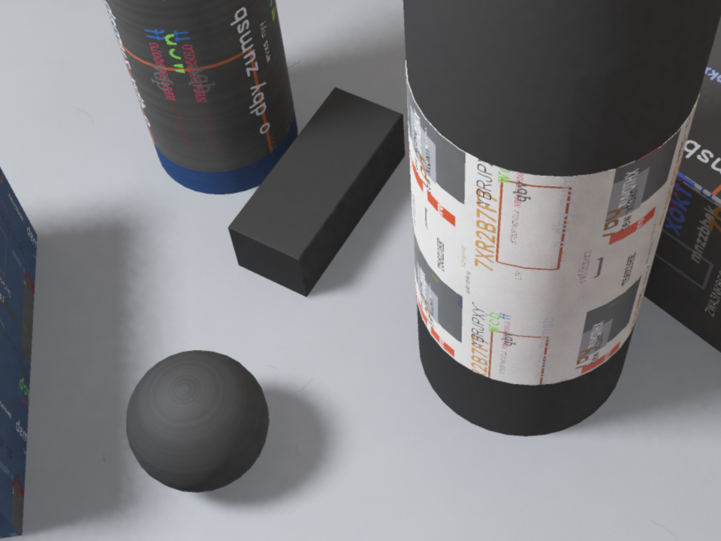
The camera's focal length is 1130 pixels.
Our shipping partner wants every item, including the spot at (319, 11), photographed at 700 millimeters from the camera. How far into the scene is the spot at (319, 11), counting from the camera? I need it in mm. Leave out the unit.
516
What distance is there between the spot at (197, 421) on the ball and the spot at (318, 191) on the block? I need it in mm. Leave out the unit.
109
